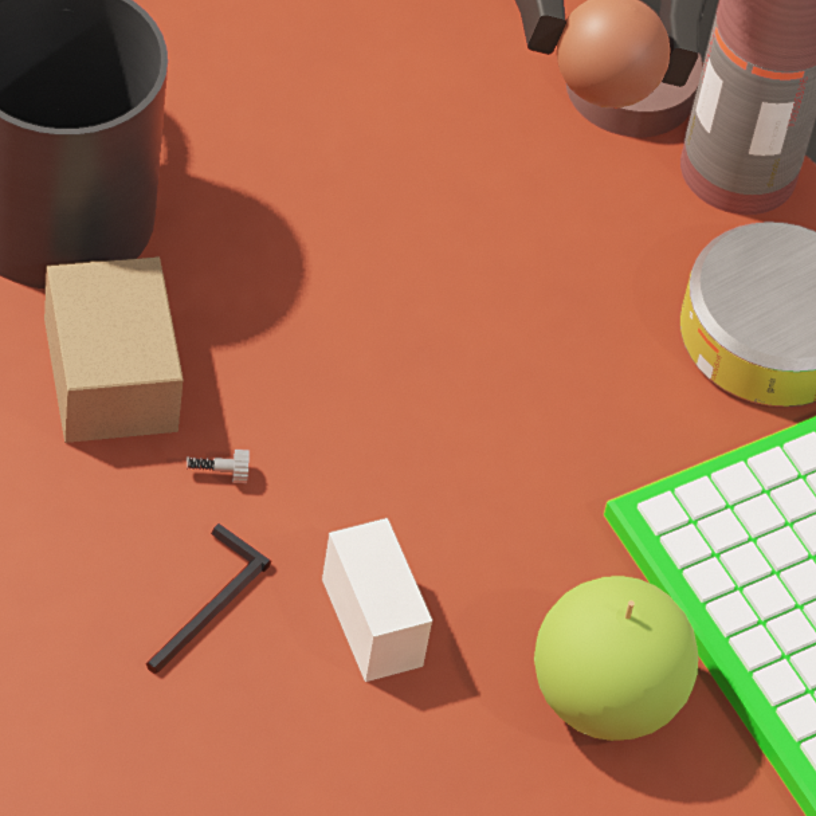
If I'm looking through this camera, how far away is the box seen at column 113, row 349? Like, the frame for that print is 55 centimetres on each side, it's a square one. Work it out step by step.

Real span ≈ 5.3 cm
Endpoints: (50, 355), (175, 343)
Apparent span = √((175 - 50)² + (355 - 343)²) = 126 px
Focal length ≈ 3730 px
Depth = focal length · real span / apparent span = 3730 · 5.3 / 126 = 156.9 cm
